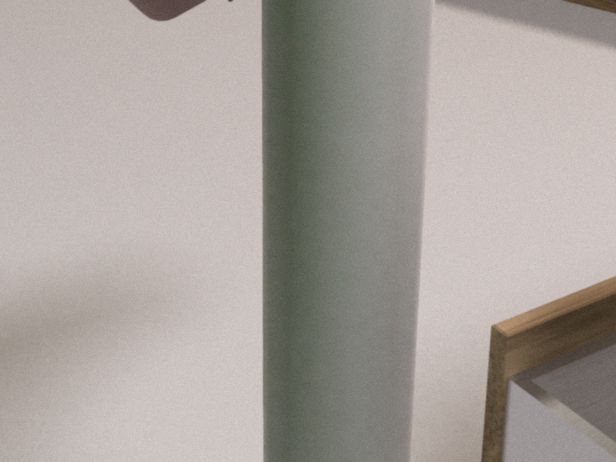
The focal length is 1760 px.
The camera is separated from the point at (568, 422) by 81.7 centimetres.
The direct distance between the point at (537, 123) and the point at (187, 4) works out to 61.3 centimetres.
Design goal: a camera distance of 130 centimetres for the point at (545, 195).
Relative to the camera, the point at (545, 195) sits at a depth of 126.2 centimetres.
